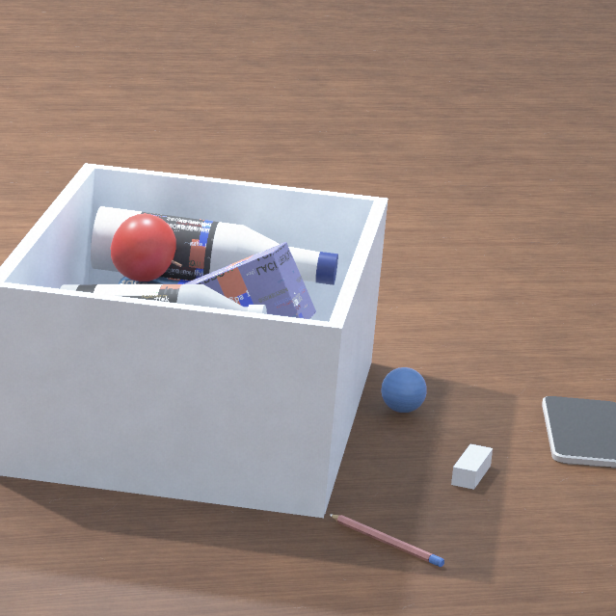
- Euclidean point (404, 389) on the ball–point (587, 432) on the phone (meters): 0.2
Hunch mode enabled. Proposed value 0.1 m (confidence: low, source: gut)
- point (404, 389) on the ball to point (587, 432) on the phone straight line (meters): 0.2
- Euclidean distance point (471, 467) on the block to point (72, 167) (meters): 1
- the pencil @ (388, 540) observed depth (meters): 2.1
